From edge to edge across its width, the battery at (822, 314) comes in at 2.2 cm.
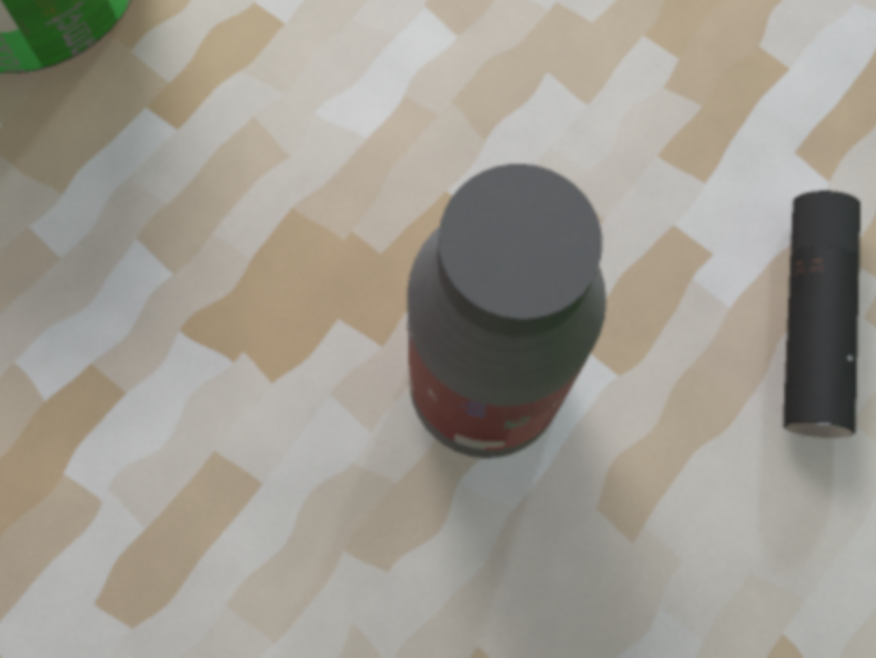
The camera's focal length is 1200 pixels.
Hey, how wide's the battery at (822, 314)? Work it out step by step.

Actual size = 2.2 cm (as stated)
There's nothing to calculate: the width is 2.2 cm.
